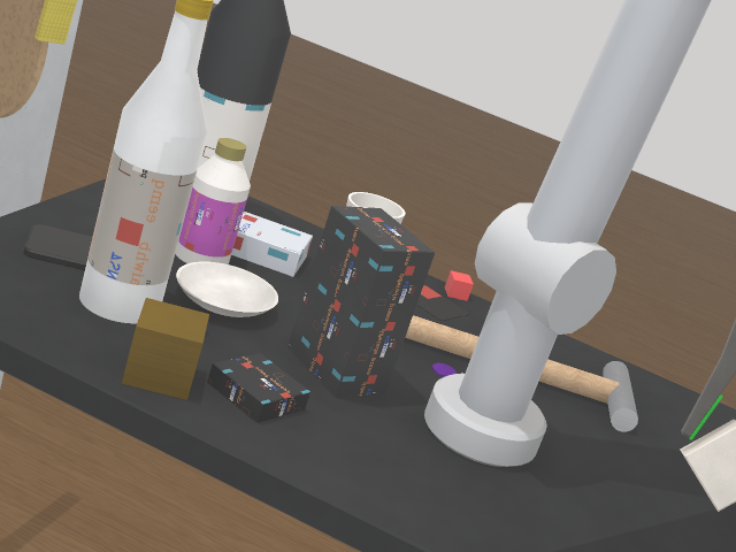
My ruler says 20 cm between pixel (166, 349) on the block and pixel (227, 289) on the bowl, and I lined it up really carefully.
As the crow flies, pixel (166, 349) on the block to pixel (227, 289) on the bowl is 20 cm.
